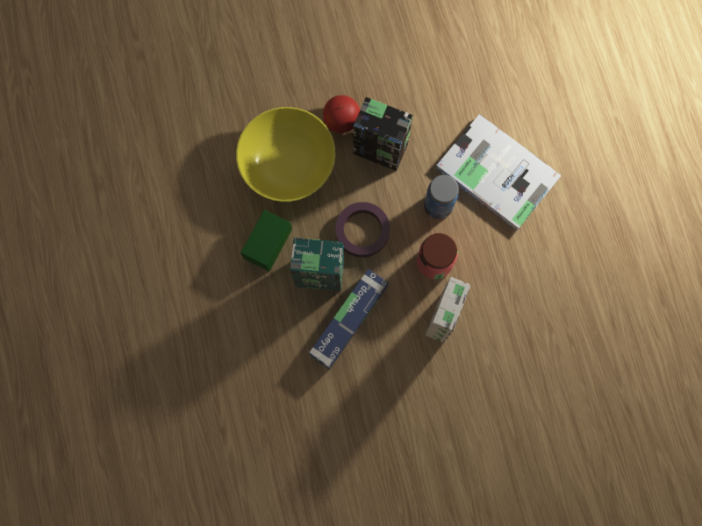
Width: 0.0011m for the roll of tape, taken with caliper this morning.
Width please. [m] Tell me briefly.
0.0011m can't be right. It looks like about 0.11m.

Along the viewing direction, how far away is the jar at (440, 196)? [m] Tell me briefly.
1.72m.

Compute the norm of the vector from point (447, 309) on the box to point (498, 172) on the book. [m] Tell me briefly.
They're about 0.36m apart.

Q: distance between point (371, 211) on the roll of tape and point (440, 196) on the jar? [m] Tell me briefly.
It comes to 0.16m.

